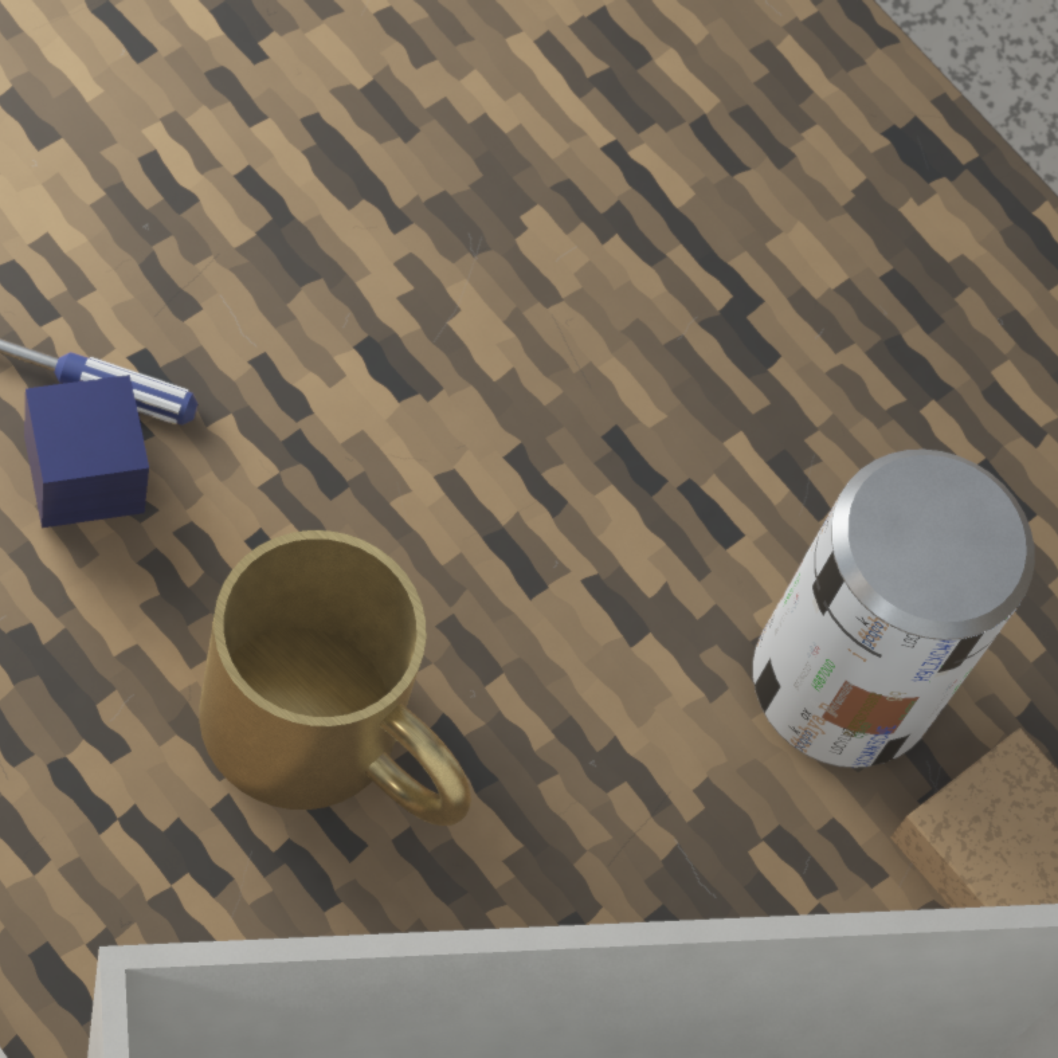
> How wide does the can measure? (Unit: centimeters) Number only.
6
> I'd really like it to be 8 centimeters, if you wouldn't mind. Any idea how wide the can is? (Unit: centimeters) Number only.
6
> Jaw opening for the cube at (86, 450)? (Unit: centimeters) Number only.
4
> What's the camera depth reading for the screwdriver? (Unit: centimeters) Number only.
109
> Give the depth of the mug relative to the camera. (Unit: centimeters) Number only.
107
